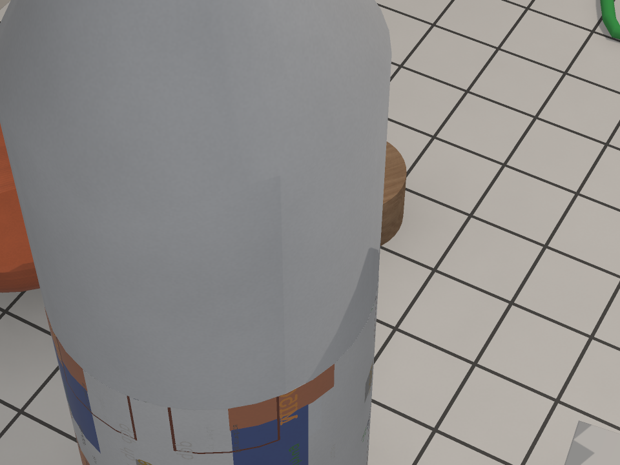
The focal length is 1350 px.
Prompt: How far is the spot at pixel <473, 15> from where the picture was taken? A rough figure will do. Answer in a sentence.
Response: The camera sees the spot at pixel <473, 15> at a depth of 26 inches.

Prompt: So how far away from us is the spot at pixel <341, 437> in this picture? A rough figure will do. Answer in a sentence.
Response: Seen from the camera, the spot at pixel <341, 437> lies at a depth of 14 inches.

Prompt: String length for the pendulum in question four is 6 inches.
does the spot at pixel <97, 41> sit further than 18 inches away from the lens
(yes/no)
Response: no

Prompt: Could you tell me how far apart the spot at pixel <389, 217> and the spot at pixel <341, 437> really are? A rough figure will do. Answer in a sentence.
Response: From the spot at pixel <389, 217> to the spot at pixel <341, 437> it is 8 inches.

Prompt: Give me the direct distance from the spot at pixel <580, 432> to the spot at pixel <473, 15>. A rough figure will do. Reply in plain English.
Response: Straight-line distance, the spot at pixel <580, 432> to the spot at pixel <473, 15>: 11 inches.

